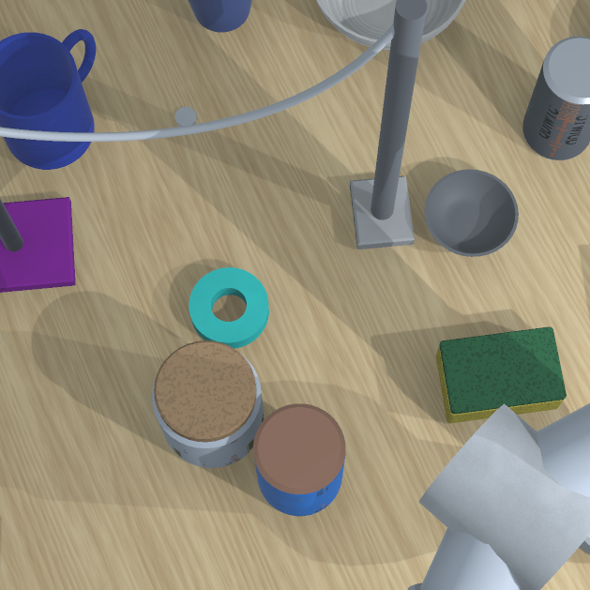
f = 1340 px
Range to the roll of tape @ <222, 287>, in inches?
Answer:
47.1 inches
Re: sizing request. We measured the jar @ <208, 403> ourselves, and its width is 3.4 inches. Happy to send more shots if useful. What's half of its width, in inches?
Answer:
1.7 inches
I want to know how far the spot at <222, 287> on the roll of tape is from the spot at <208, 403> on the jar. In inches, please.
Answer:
6.1 inches
